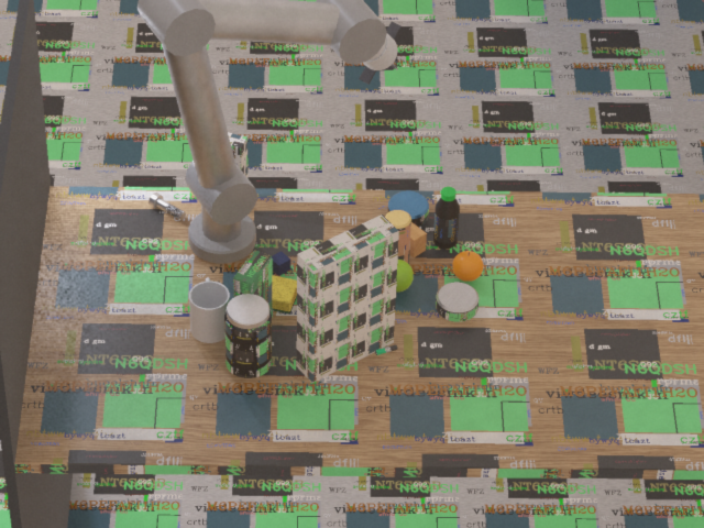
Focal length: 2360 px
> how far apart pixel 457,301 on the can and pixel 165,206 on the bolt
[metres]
About 0.65 metres, straight-line.
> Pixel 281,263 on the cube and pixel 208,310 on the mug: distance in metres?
That's roughly 0.25 metres.
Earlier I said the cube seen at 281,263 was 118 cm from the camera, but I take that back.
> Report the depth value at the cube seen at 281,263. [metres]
Roughly 4.74 metres.
